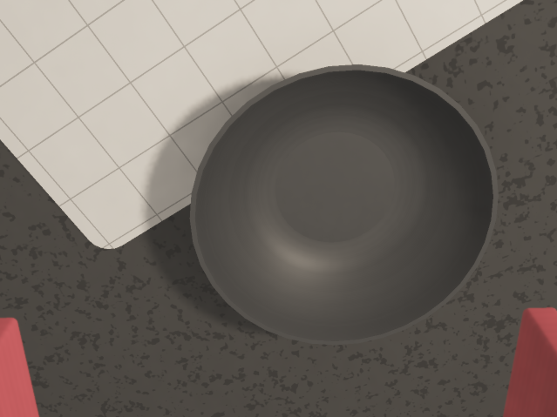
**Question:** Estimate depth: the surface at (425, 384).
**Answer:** about 48.3 centimeters

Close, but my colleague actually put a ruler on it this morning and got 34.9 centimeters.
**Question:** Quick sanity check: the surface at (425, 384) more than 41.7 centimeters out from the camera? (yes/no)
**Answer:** no

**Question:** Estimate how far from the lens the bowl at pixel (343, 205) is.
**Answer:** about 29.5 centimeters

